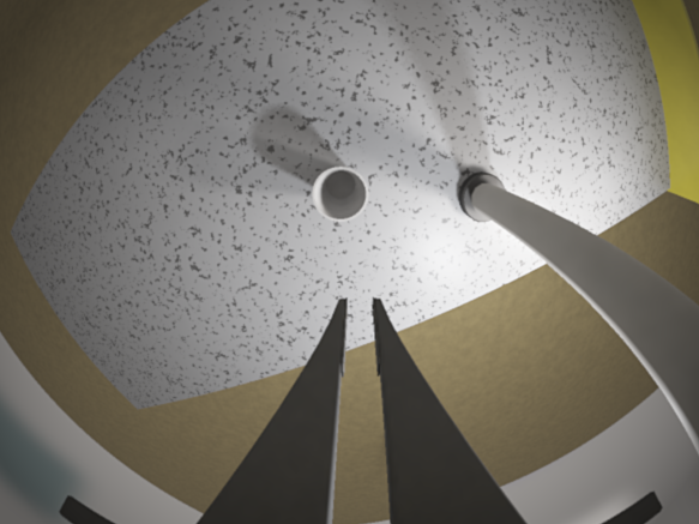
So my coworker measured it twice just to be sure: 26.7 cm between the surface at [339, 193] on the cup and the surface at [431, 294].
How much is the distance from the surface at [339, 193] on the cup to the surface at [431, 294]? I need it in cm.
From what you told me, 26.7 cm.

